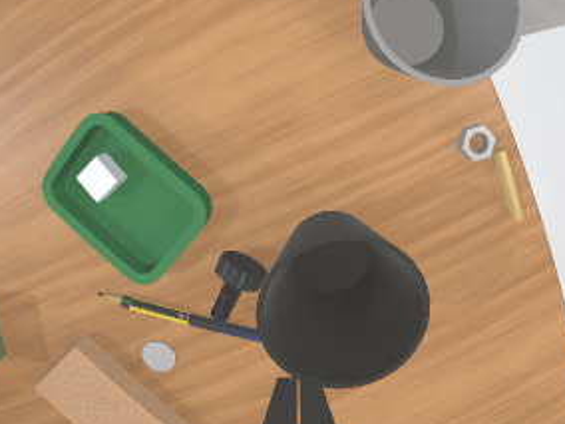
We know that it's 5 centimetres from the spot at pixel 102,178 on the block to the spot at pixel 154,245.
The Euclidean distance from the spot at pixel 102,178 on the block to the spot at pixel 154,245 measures 5 centimetres.
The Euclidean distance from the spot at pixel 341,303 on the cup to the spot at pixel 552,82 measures 104 centimetres.
